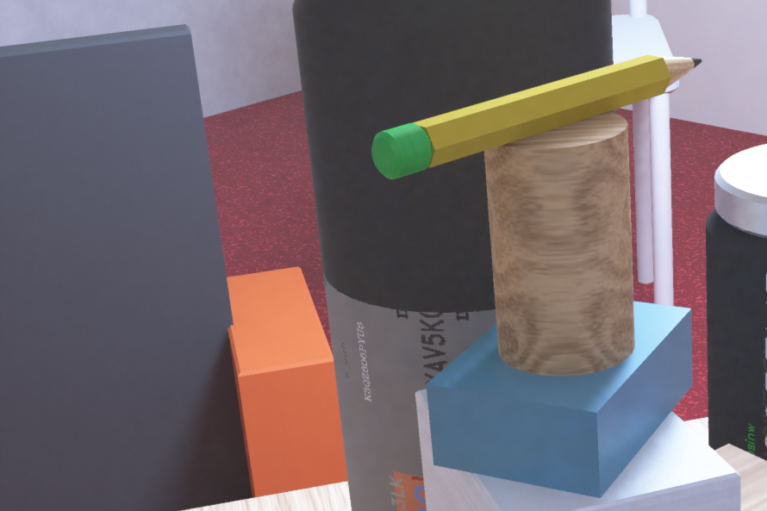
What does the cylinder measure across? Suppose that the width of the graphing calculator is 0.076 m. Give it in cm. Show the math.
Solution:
Distance from the camera ≈ 32.6 cm
Edge pixels: (491, 250), (631, 240)
Apparent span = √((631 - 491)² + (250 - 240)²) = 140 px
Focal length ≈ 1450 px
Real span = distance from the camera · apparent span / focal length = 32.6 · 140 / 1450 = 3.1 cm
